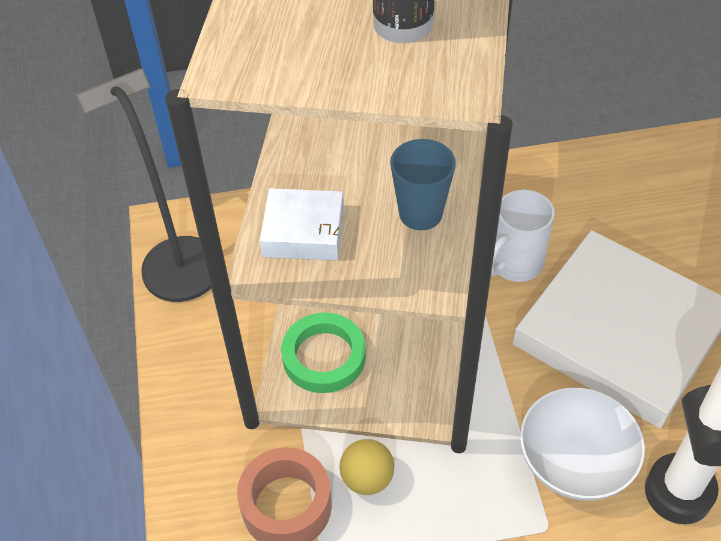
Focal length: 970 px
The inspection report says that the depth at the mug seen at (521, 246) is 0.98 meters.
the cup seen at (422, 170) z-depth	0.79 meters
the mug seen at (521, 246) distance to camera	0.98 meters
